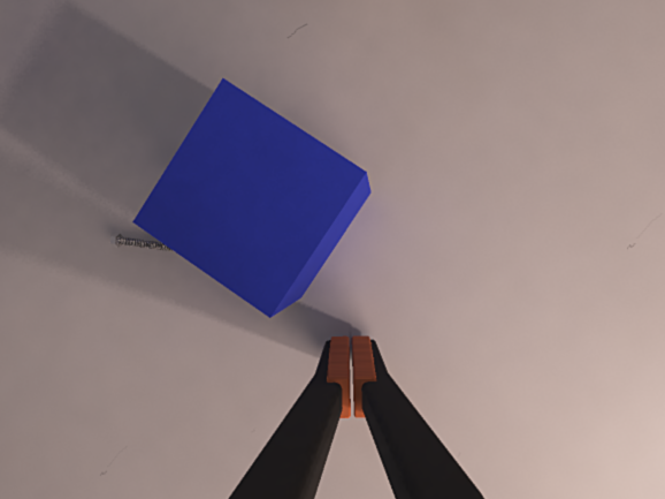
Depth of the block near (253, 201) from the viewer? 11.9 cm
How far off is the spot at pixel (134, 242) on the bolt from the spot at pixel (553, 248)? 15.2 cm
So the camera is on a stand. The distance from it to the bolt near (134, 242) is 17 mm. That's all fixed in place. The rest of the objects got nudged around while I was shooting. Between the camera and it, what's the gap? That 17 mm doesn't fit this picture. I'd estimate 16.8 cm.
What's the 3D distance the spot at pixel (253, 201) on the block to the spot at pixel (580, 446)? 13.9 cm
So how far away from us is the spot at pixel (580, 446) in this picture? 15.4 cm
